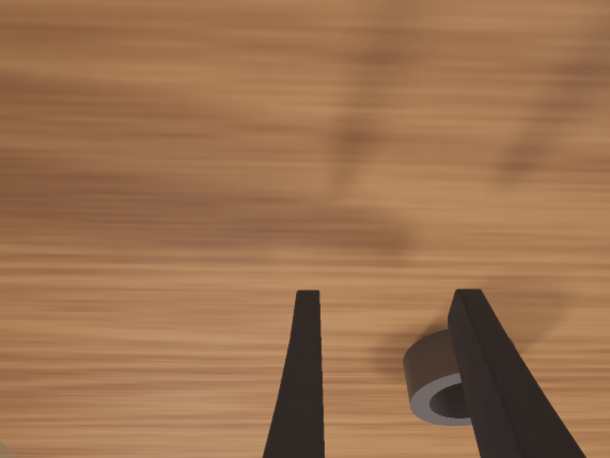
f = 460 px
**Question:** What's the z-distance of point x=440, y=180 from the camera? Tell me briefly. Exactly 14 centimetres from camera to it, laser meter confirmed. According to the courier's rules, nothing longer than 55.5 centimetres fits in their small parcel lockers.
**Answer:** The range from the camera to point x=440, y=180 is 14 centimetres.

